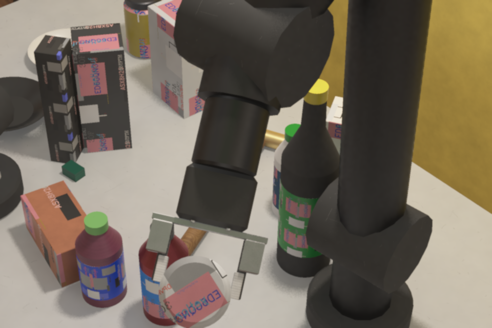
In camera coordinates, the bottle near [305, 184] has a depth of 123 cm.
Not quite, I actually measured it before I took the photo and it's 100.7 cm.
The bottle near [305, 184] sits 100.7 cm from the camera.
